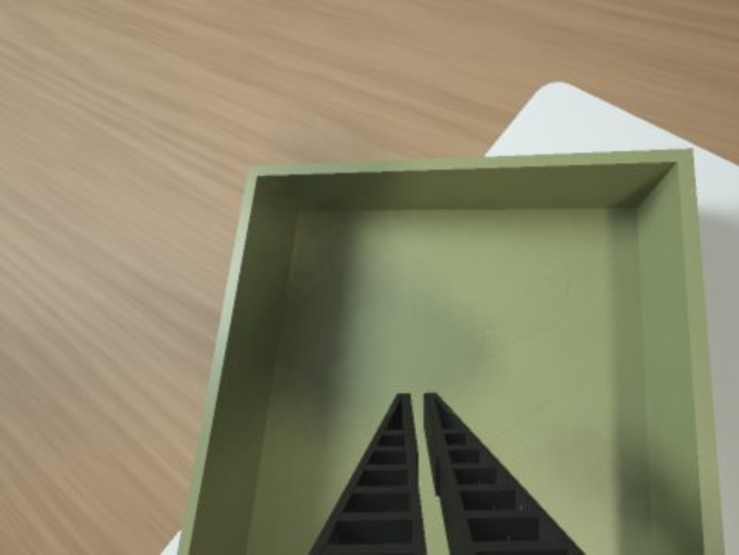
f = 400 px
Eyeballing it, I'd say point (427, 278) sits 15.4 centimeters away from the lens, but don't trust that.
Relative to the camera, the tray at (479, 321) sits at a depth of 19.6 centimeters.
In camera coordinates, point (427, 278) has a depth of 20.9 centimeters.
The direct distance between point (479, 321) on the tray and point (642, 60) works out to 16.8 centimeters.
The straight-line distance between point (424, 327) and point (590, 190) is 10.2 centimeters.
